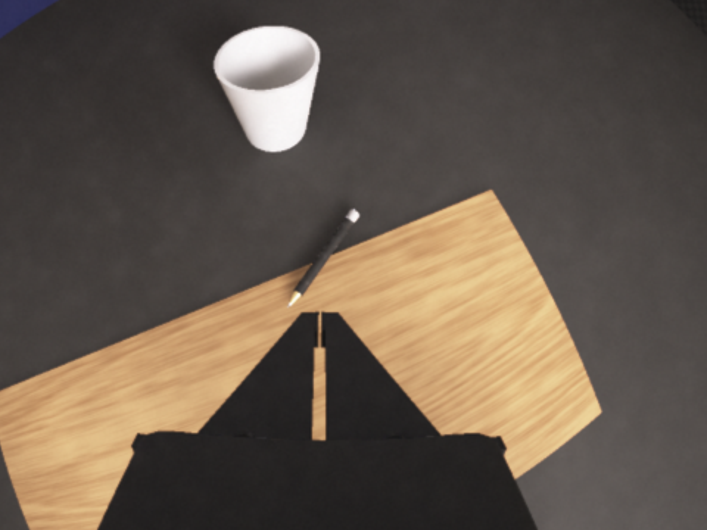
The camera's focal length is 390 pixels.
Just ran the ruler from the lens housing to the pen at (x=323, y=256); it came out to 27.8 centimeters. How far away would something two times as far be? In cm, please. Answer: 55.6 centimeters
